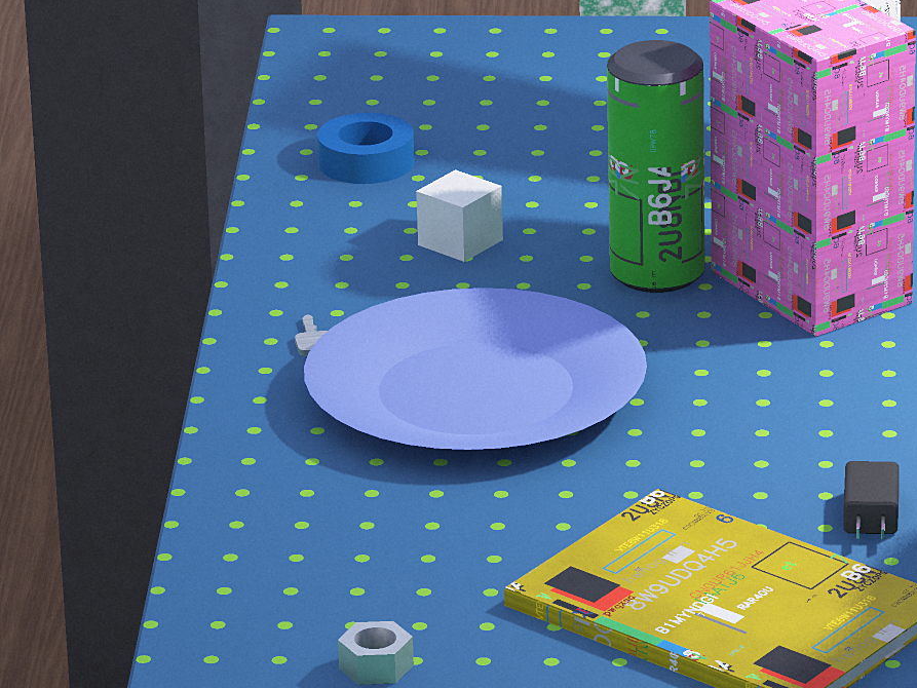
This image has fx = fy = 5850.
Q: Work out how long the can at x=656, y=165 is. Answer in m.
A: 0.14
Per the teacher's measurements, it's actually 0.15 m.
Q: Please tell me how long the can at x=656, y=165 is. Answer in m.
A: 0.15
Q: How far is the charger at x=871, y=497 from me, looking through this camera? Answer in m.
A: 3.2
